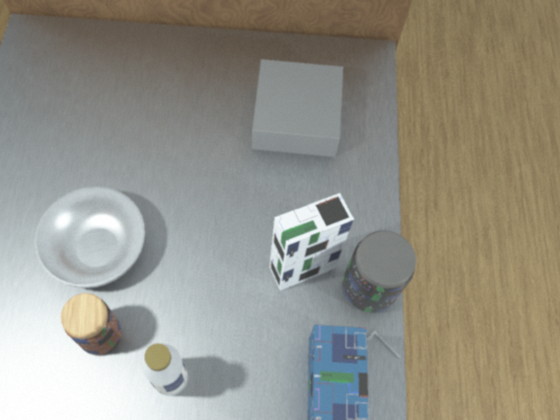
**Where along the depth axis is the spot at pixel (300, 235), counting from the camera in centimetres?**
The depth is 71.2 centimetres.

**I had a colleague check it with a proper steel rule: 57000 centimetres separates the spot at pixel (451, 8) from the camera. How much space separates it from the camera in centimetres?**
About 225.4 centimetres, going by the photo. Is 57000 centimetres a typo?

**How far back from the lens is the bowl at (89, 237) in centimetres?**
The bowl at (89, 237) sits about 87.6 centimetres away.

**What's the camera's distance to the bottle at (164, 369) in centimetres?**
69 centimetres.

